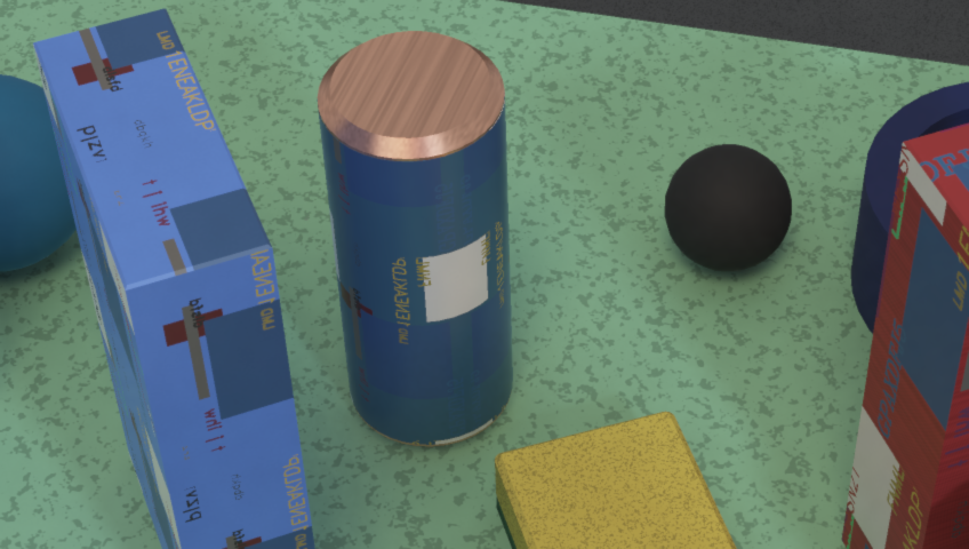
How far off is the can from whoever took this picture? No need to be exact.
0.62 m.

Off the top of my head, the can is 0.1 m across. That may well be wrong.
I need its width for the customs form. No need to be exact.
0.05 m.

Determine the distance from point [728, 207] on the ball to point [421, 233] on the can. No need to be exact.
0.14 m.

